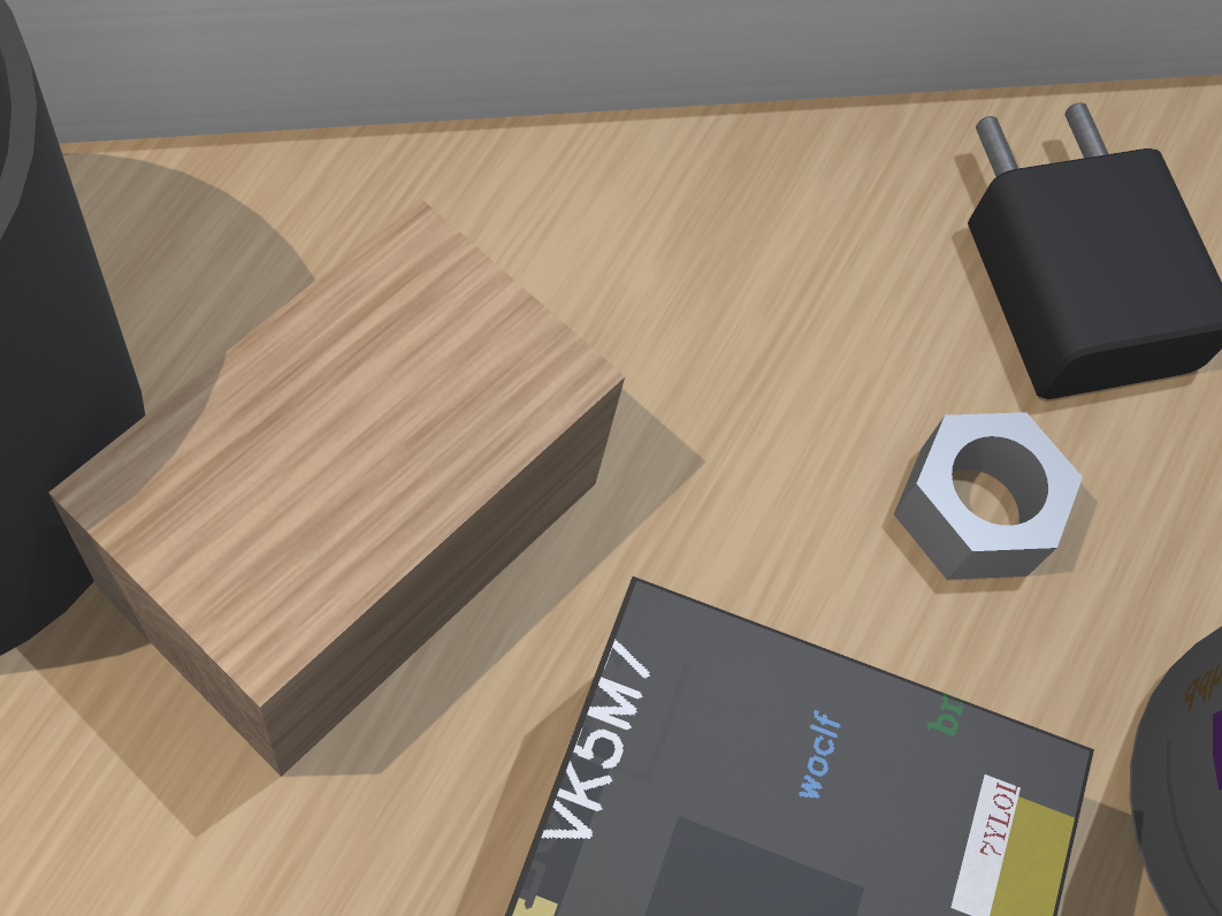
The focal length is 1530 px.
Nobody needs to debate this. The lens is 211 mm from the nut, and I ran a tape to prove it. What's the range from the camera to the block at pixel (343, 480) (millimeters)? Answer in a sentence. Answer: Seen from the camera, the block at pixel (343, 480) lies at a depth of 174 mm.
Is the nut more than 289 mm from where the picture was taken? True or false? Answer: false
